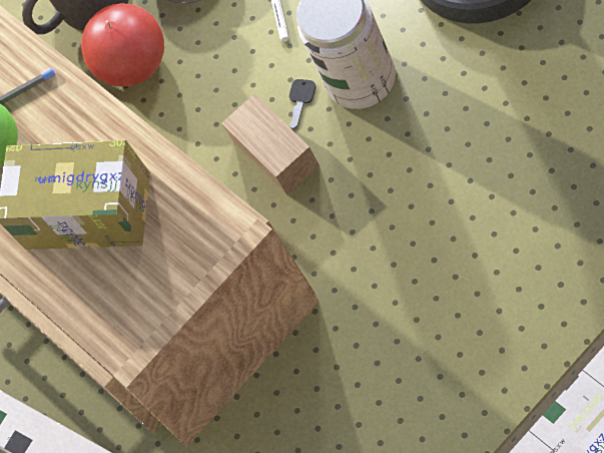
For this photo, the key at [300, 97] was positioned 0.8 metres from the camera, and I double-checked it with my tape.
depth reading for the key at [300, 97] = 0.8 metres.
